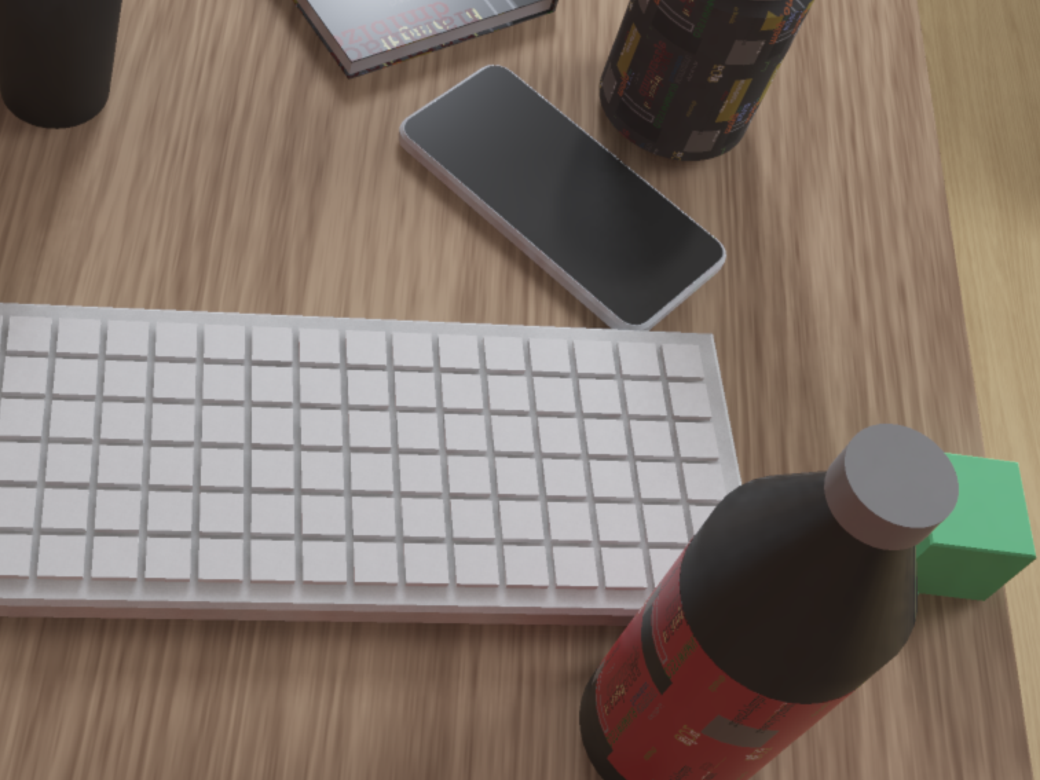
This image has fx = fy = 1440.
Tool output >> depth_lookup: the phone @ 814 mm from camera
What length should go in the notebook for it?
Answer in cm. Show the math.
Distance from the camera ~ 81.4 cm (given)
Opposite edges: (445, 94), (683, 300)
Size in pixels = sqrt((683 - 445)**2 + (300 - 94)**2) = 315 px
Physical size = distance from the camera * size in pixels / focal length = 81.4 * 315 / 1440 = 17.8 cm
